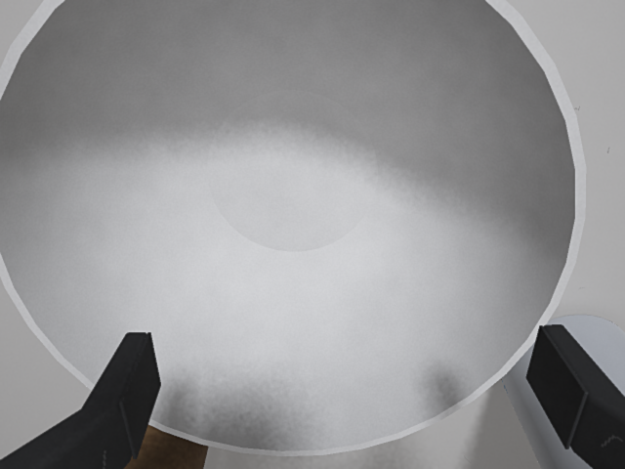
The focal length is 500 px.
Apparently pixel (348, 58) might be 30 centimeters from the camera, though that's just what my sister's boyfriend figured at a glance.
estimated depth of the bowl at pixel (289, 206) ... 22.1 centimeters
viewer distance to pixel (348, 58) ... 18.6 centimeters
